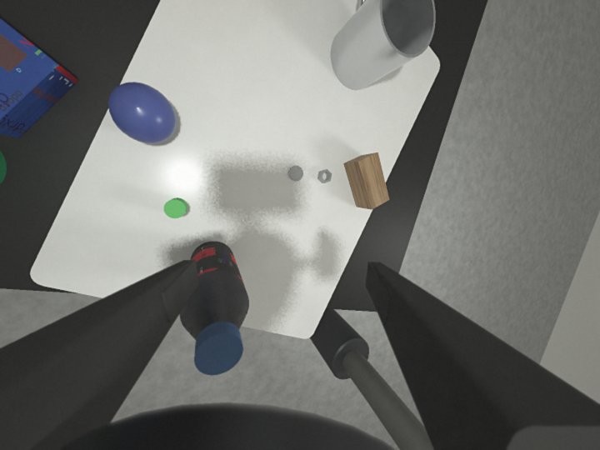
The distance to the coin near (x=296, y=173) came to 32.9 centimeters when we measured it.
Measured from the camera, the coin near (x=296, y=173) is 32.9 centimeters away.
